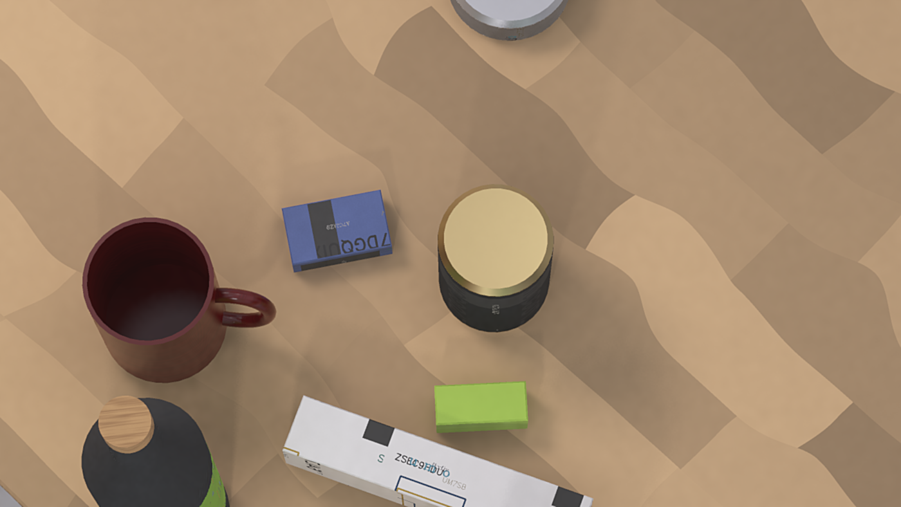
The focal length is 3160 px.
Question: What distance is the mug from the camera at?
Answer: Approximately 211 centimetres.

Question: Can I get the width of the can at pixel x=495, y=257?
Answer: My estimate is 7 centimetres.

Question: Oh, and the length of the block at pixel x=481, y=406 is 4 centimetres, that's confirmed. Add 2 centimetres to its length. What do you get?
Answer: That would be 6 centimetres.

